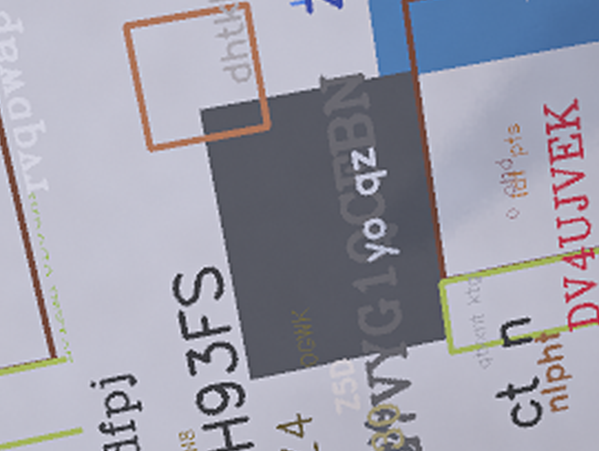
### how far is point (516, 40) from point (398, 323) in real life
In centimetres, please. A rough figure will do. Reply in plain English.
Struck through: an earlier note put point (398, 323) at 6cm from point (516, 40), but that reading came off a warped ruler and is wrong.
My estimate is 5cm.

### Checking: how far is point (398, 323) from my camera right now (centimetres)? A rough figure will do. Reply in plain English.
Approximately 14cm.

